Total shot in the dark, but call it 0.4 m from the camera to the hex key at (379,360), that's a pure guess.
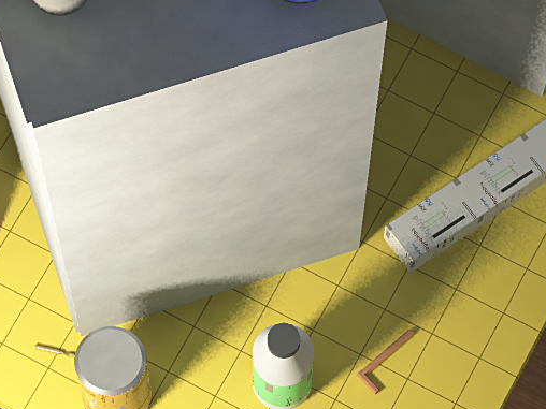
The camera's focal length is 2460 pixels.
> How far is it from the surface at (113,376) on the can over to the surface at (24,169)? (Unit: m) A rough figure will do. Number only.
0.3
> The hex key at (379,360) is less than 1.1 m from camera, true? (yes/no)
No.
